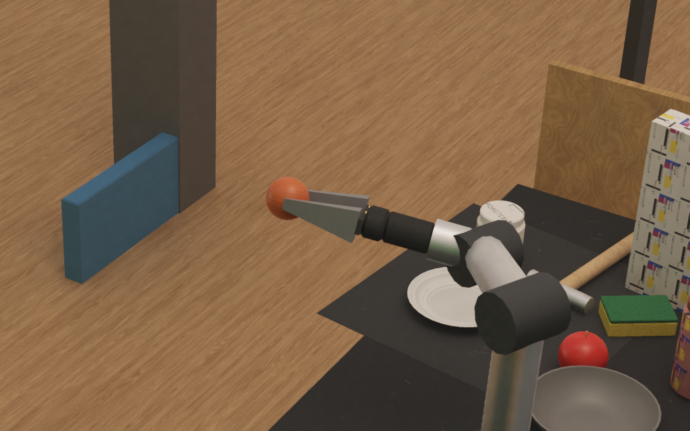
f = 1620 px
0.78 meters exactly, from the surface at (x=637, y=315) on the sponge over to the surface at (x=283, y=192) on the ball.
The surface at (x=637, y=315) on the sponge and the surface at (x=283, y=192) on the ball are 0.78 meters apart.
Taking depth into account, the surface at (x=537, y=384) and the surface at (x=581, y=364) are 0.1 meters apart.
